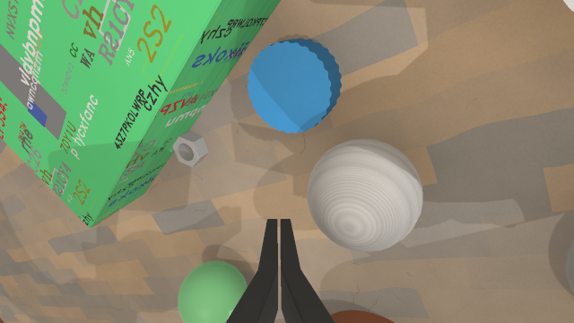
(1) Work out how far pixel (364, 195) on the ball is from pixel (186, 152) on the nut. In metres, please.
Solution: Roughly 0.113 m.
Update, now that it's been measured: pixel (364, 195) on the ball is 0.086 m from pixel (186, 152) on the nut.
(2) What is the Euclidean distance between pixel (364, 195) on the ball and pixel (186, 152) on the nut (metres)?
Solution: 0.086 m.
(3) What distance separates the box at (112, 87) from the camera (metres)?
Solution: Roughly 0.09 m.
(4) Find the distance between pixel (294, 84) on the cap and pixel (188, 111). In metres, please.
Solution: Roughly 0.043 m.
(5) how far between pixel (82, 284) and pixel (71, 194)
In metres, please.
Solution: Roughly 0.168 m.
